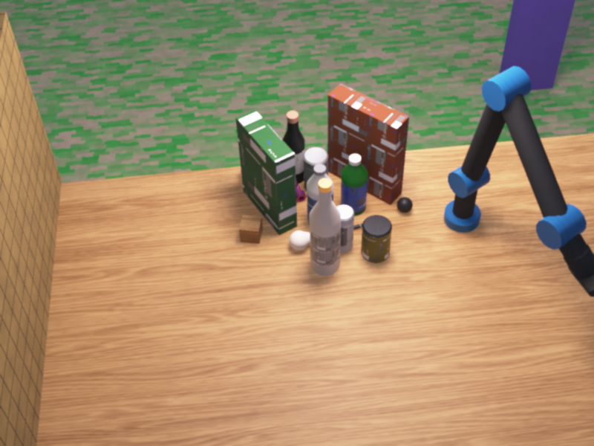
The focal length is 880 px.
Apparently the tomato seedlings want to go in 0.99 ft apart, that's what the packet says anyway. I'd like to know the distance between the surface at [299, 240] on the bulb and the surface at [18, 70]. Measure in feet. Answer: 2.6 ft
